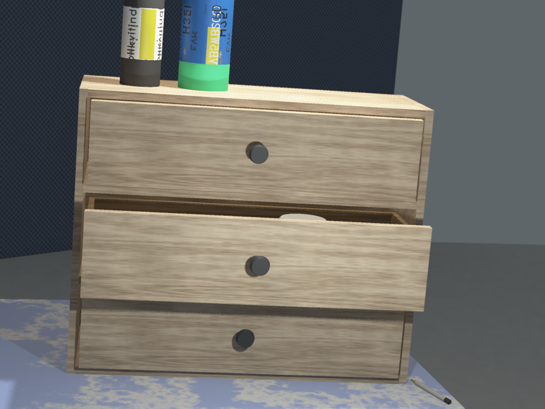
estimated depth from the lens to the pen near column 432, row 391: 180 centimeters.
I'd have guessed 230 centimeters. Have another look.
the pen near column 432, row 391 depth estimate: 180 centimeters.
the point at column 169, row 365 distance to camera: 178 centimeters.
